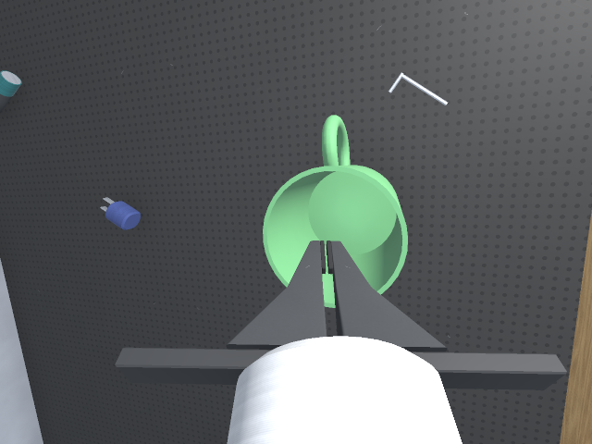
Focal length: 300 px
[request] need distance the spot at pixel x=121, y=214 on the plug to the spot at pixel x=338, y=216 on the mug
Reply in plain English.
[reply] About 25.1 centimeters.
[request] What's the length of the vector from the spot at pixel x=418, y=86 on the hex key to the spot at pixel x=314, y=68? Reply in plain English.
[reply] roughly 9.6 centimeters
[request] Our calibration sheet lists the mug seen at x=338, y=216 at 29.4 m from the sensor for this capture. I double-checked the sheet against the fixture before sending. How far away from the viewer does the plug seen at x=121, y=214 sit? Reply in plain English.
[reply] 34.7 centimeters or so.
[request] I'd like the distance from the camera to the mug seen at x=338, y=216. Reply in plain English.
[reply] It looks closer to 29.4 centimeters, so I'd double-check that 29.4 m.
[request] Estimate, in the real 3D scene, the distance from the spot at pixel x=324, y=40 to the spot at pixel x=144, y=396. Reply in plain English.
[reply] About 51 centimeters, straight-line.
